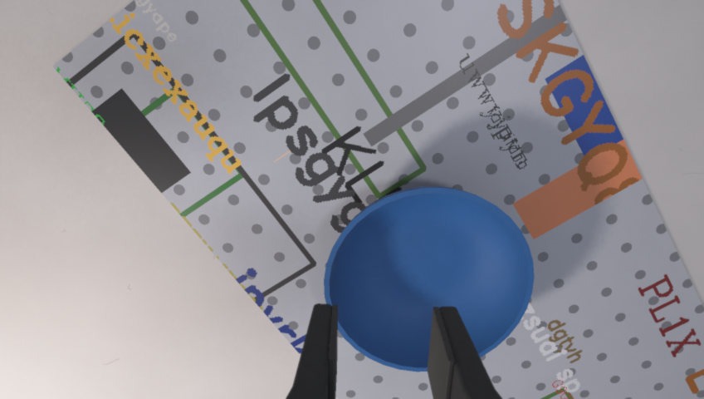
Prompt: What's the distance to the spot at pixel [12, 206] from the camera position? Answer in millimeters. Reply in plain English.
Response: Depth: 279mm.

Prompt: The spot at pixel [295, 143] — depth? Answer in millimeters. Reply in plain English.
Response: It's about 264mm away.

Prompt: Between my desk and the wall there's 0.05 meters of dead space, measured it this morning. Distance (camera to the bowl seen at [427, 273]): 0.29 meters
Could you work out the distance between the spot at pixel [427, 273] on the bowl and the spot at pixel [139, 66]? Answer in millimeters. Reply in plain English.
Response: Straight line: 204mm.

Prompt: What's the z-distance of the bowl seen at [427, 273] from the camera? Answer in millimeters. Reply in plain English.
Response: It's 290mm, as stated.

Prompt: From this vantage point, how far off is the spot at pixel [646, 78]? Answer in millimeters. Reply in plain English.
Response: The depth is 254mm.

